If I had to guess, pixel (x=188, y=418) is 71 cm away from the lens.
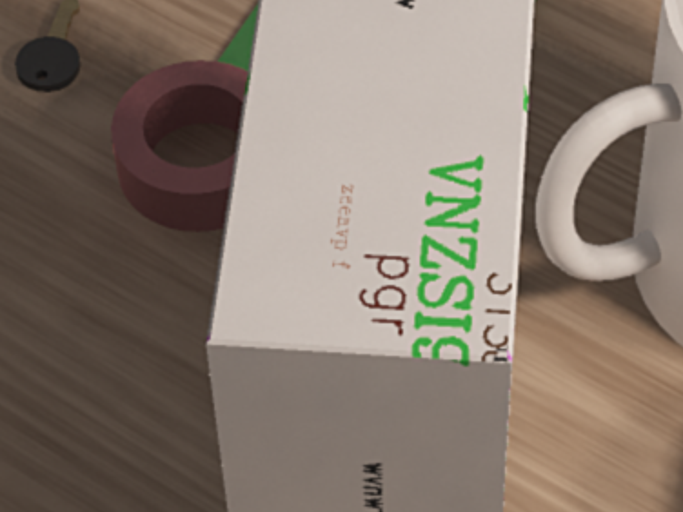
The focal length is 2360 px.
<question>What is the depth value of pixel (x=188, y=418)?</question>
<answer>67 cm</answer>
